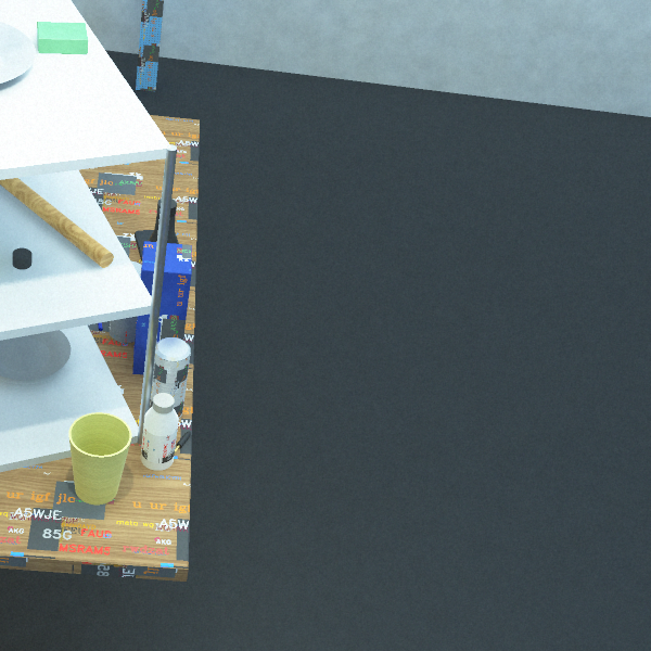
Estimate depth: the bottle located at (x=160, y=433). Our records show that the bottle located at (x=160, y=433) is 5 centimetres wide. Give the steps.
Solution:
Real size = 5.0 cm (from the question)
Edge pixels: (143, 429), (176, 433)
Apparent size = √((176 − 143)² + (433 − 429)²) = 33 px
Focal length ≈ 1250 px
Distance from the camera = focal length × real size / apparent size = 1250 × 5.0 / 33 = 189.4 cm
